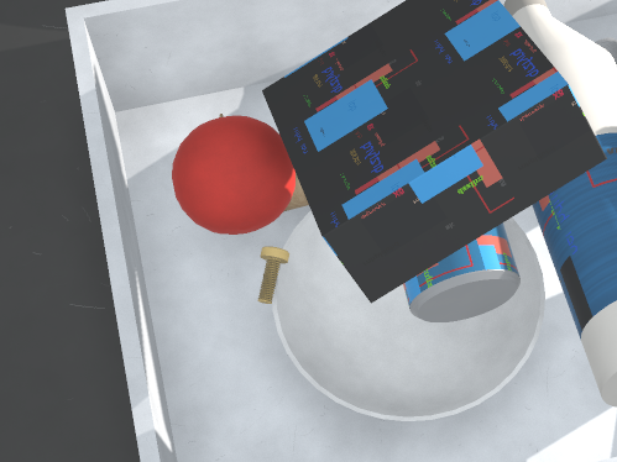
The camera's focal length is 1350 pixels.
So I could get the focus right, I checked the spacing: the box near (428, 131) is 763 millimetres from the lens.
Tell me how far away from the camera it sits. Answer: The stated value is 763 millimetres.
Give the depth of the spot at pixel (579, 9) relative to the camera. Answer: It's 1034 millimetres away.
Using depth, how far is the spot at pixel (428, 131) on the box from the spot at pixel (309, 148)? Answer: Straight line: 85 millimetres.
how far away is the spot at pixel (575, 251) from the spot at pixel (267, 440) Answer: 241 millimetres
